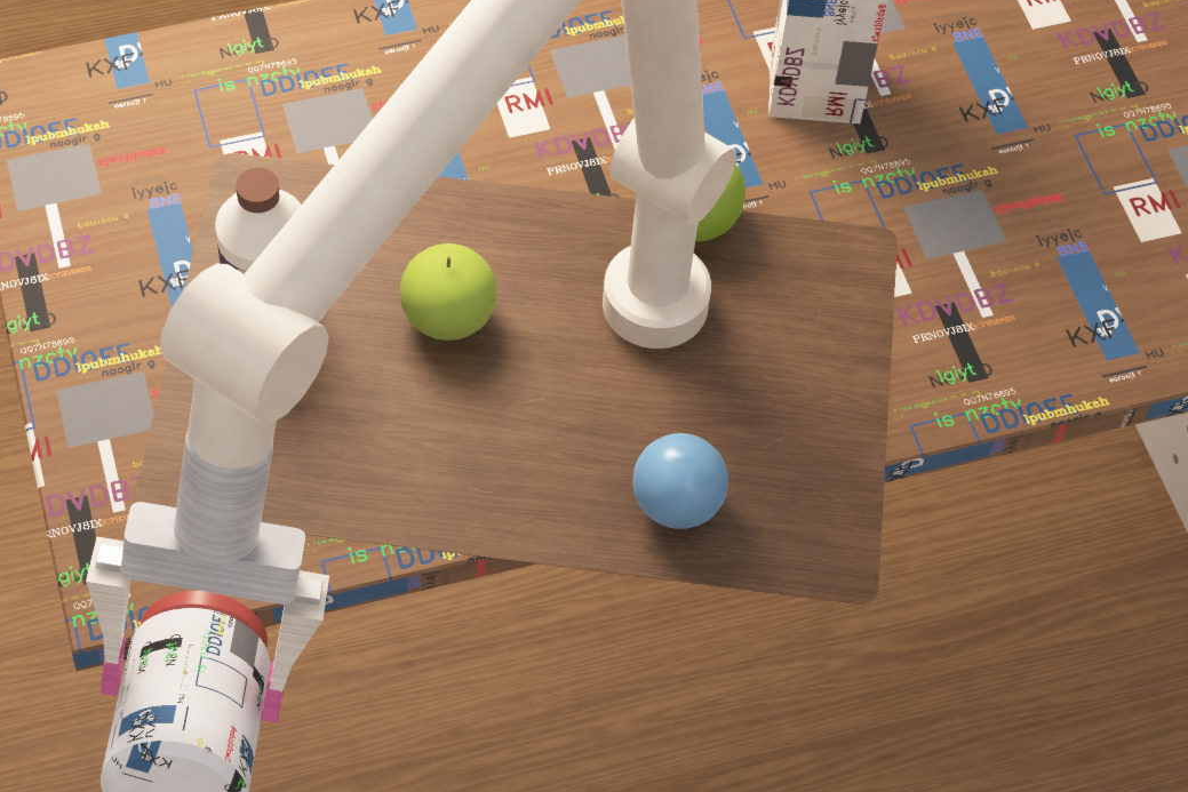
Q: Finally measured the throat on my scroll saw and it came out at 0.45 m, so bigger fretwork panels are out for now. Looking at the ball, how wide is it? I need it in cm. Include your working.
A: Depth: about 174.2 cm
Endpoints: (638, 502), (722, 459)
Apparent span = sqrt((722 - 638)^2 + (502 - 459)^2) = 94 px
Focal length: about 2520 px
Actual span = depth * apparent span / focal length = 174.2 * 94 / 2520 = 6.5 cm
